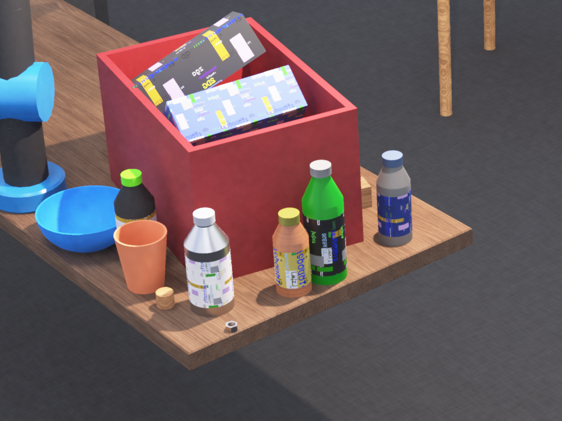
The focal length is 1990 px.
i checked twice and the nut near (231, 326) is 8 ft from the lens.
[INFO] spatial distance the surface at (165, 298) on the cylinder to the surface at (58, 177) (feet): 1
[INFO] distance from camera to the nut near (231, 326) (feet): 8
